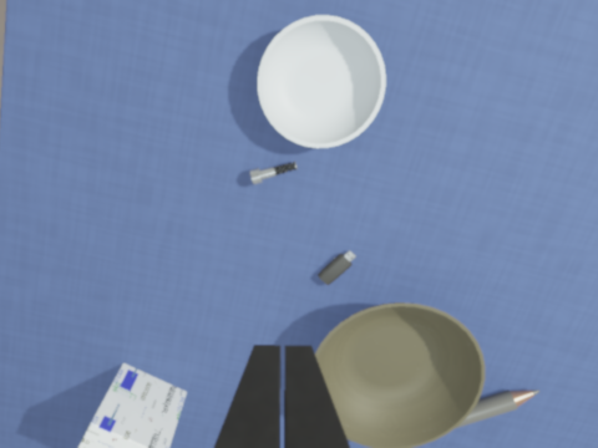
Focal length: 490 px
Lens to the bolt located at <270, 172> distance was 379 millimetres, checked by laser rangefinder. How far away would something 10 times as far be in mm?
3790
